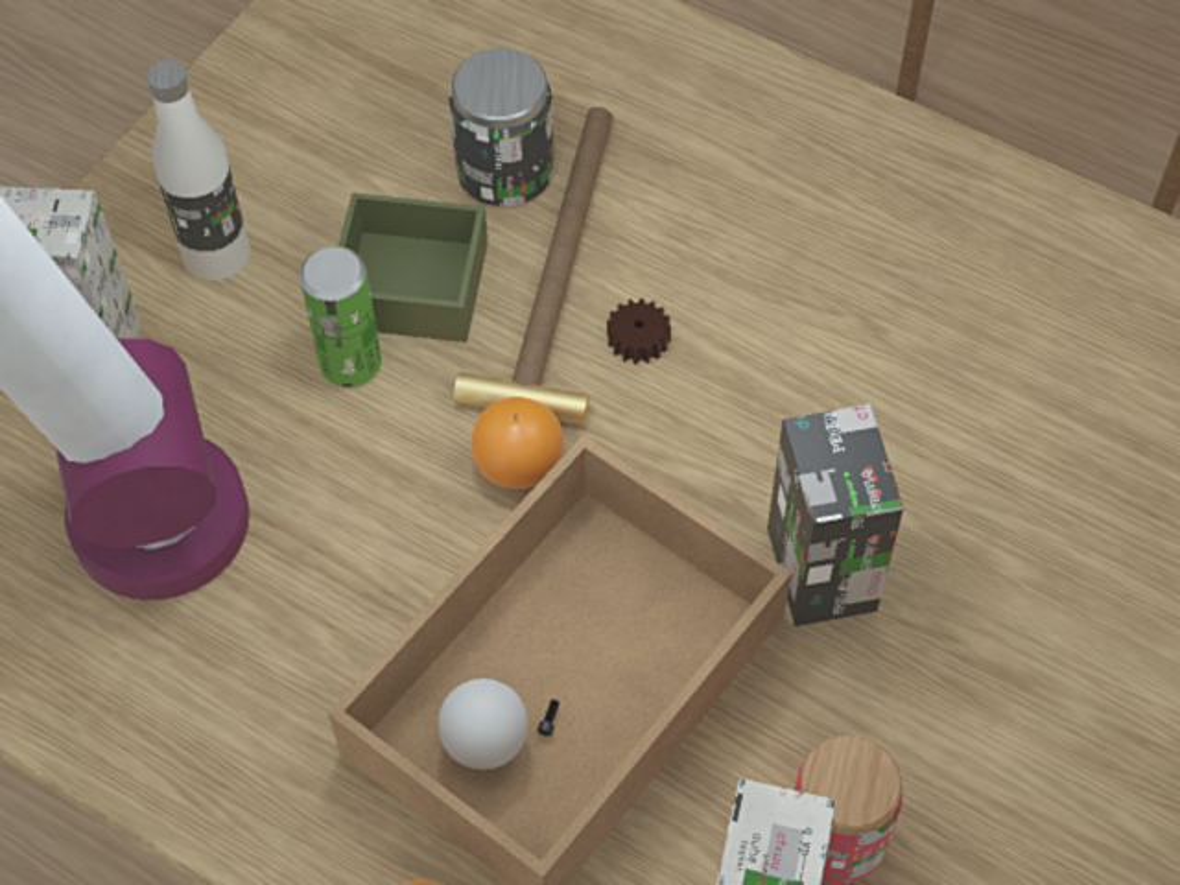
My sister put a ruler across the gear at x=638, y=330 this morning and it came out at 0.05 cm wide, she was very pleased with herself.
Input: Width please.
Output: About 0.05 m, going by the photo. Is 0.05 cm a typo?
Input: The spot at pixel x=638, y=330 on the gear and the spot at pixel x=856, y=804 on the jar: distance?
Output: 0.49 m
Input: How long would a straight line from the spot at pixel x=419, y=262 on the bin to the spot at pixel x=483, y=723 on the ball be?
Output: 0.48 m
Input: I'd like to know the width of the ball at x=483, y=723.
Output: 0.06 m
